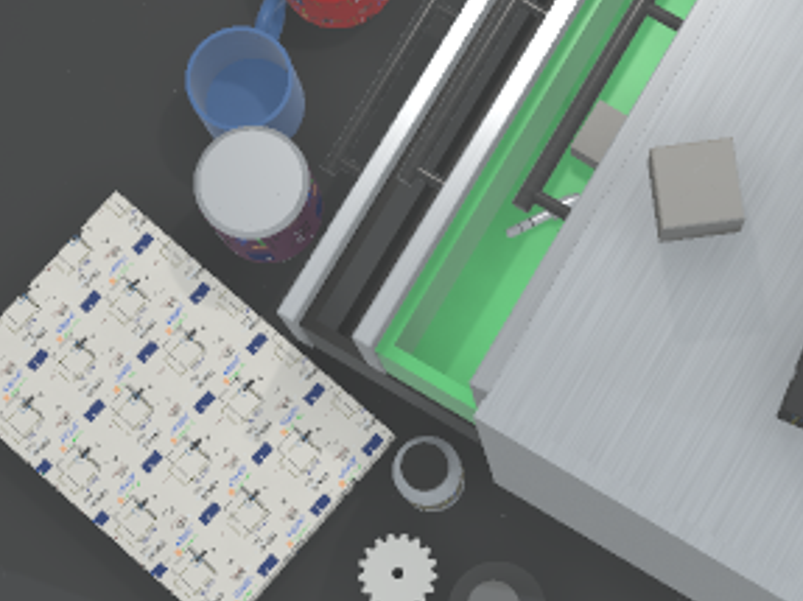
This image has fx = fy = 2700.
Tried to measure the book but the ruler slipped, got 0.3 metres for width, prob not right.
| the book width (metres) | 0.17 |
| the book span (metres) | 0.25 |
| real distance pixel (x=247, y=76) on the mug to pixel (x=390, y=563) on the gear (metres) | 0.34 |
